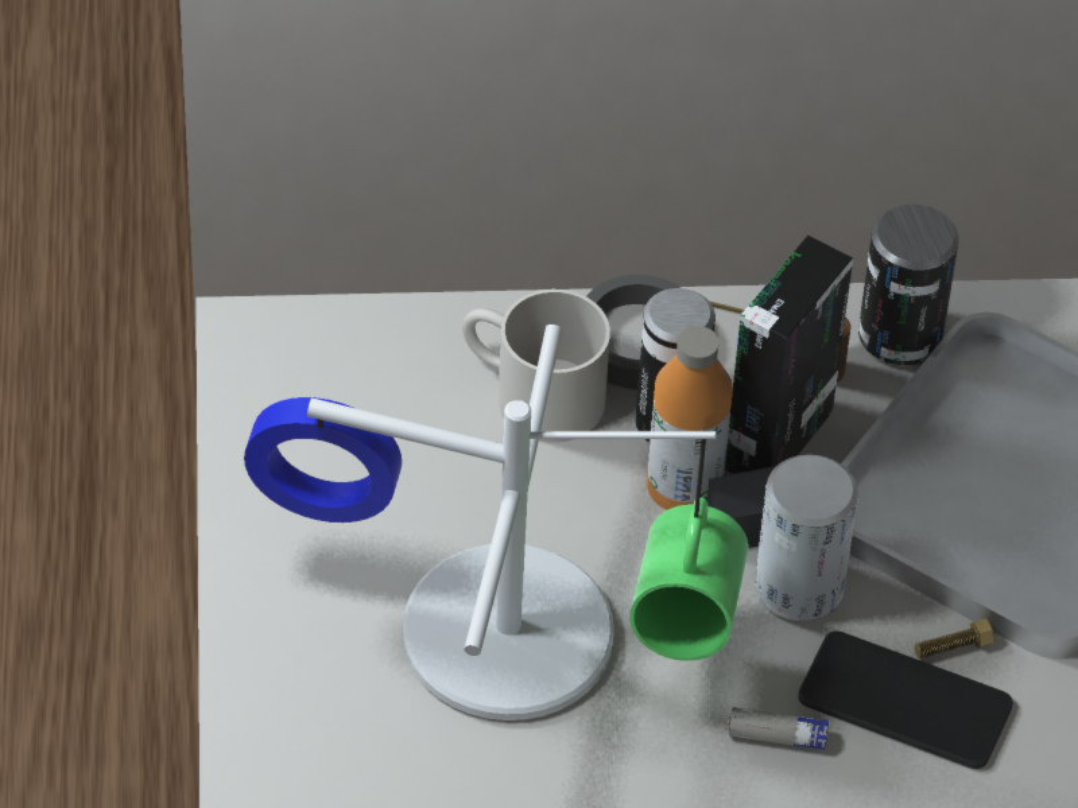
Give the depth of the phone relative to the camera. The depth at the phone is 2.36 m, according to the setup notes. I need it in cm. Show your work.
Distance ≈ 236.0 cm (your figure)
There's nothing to calculate: the depth is 236.0 cm.
